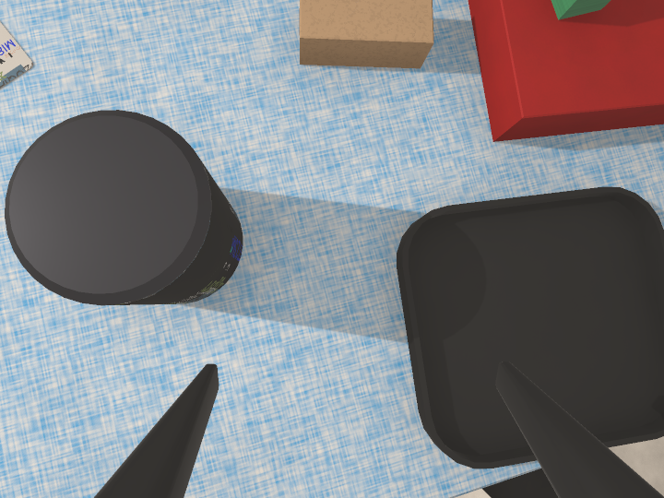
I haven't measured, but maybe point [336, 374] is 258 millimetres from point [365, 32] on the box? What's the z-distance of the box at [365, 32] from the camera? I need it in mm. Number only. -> 262
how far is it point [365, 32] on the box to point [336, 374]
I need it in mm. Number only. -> 204
